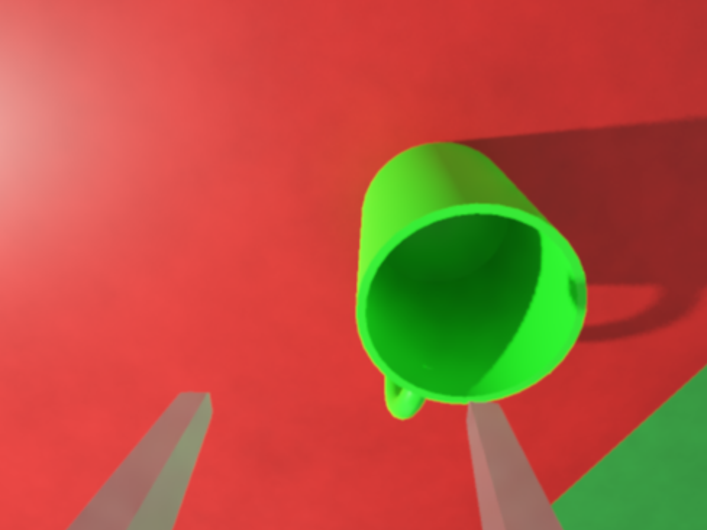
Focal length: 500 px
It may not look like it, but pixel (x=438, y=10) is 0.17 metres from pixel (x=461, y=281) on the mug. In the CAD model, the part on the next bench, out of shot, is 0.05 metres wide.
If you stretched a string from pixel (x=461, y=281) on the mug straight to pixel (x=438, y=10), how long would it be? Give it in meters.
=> 0.17
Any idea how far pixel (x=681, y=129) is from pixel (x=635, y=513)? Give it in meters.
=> 1.82
